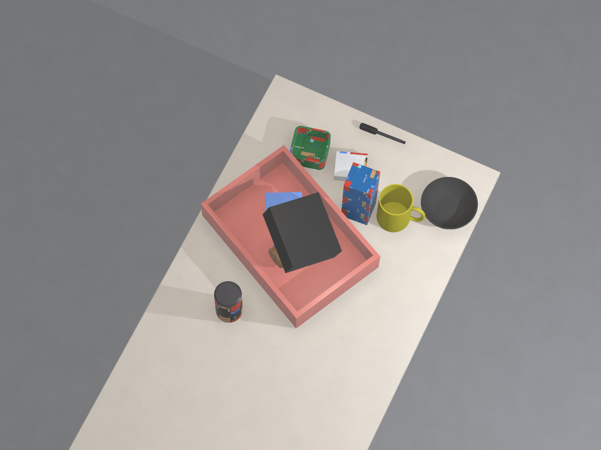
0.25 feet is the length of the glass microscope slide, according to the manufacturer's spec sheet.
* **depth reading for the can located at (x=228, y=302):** 12.9 feet
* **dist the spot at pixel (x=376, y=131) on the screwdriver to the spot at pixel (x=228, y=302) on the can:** 2.1 feet
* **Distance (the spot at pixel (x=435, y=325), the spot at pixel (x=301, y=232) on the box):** 3 feet
